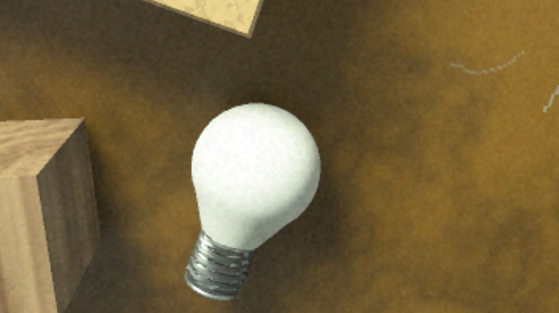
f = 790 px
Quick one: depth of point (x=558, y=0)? About 178 mm.
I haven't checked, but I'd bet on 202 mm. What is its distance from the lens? About 178 mm.
